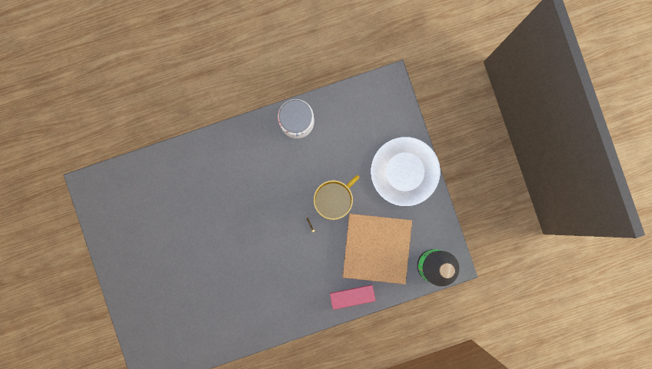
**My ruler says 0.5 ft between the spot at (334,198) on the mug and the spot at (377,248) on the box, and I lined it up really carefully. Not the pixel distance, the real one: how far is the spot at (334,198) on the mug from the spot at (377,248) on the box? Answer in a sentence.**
The distance from the spot at (334,198) on the mug to the spot at (377,248) on the box is 0.5 ft.

